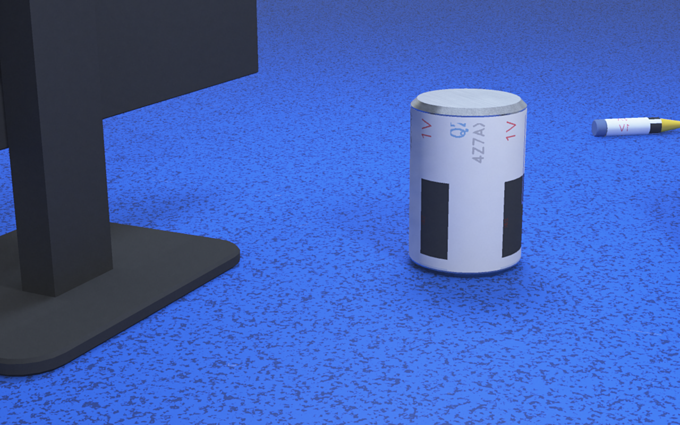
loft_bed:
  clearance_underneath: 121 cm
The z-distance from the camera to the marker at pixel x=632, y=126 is 108 cm.
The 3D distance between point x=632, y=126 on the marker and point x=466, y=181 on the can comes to 45 cm.
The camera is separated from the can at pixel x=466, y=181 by 68 cm.
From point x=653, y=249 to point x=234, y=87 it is 72 cm.
